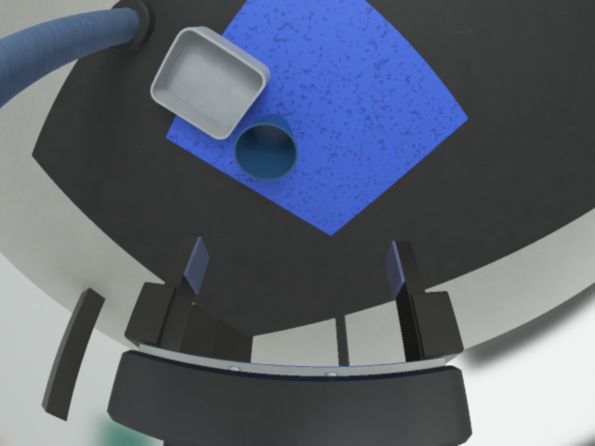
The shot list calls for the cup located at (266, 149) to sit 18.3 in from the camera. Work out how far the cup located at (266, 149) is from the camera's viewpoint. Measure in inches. ~16.1 in
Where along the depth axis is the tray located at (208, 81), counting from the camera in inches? ~13.2 in
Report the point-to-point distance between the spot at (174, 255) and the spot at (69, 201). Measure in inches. ~60.9 in
